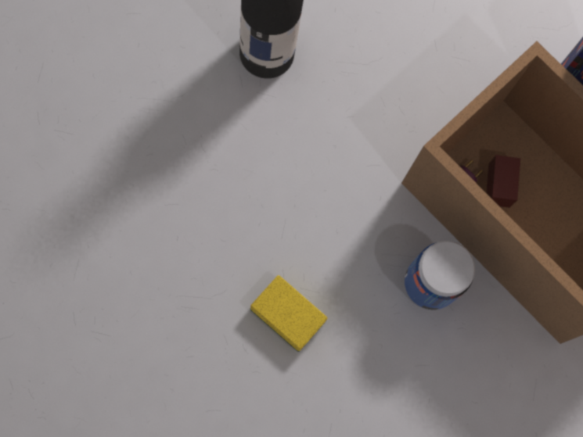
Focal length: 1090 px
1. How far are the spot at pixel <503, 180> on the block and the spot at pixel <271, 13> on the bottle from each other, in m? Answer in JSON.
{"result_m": 0.38}
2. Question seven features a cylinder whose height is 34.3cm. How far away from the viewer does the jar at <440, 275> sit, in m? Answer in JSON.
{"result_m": 1.33}
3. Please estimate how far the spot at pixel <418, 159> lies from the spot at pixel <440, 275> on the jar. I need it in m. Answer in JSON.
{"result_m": 0.15}
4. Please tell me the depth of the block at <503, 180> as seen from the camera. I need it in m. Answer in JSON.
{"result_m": 1.43}
